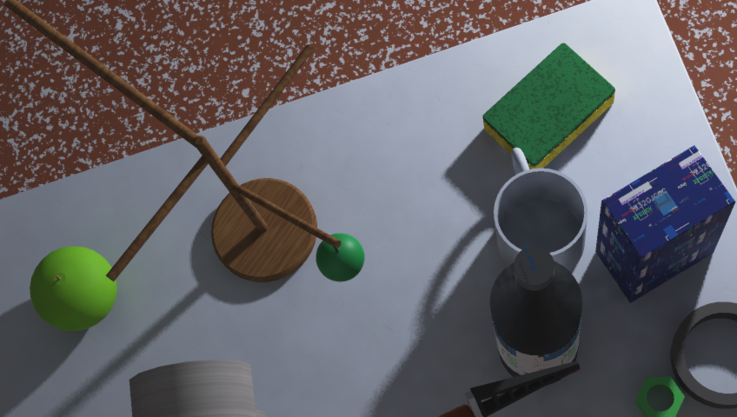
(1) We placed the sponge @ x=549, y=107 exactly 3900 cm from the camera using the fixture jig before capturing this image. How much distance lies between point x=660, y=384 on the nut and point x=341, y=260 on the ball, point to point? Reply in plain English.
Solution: roughly 32.8 cm
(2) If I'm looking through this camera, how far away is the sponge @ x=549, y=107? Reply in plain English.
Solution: It looks closer to 128.7 cm, so I'd double-check that 3900 cm.
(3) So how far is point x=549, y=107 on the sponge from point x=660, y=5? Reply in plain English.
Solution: Close to 111.4 cm.
